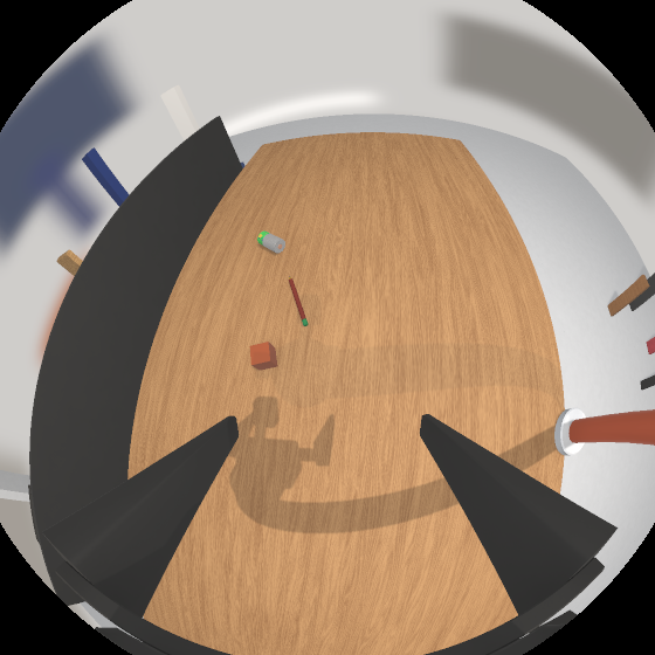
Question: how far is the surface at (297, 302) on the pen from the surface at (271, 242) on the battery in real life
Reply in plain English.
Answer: Roughly 16 cm.

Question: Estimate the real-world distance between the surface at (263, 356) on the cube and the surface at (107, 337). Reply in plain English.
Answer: Somewhere around 48 cm.

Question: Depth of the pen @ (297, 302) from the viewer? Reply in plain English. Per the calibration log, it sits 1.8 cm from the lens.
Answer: 1.8 cm can't be right. It looks like about 43 cm.

